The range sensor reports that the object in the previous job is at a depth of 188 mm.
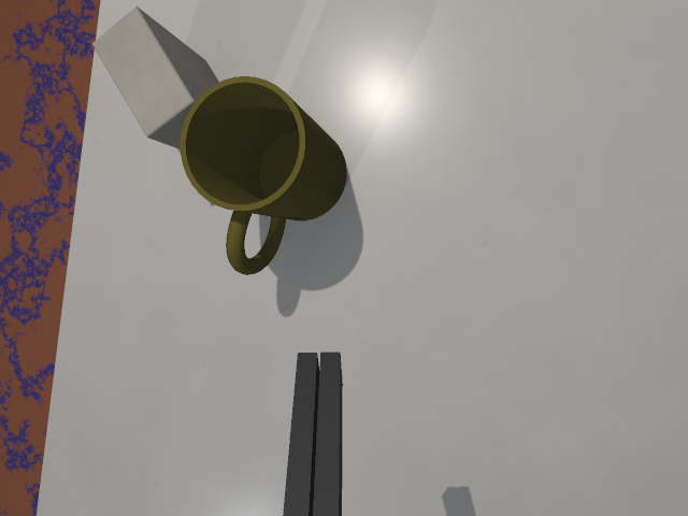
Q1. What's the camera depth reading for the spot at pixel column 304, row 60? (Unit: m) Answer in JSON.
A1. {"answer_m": 0.332}

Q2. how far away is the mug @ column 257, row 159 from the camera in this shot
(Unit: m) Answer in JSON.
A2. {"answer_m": 0.33}

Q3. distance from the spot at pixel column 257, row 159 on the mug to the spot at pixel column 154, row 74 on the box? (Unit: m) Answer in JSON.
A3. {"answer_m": 0.086}

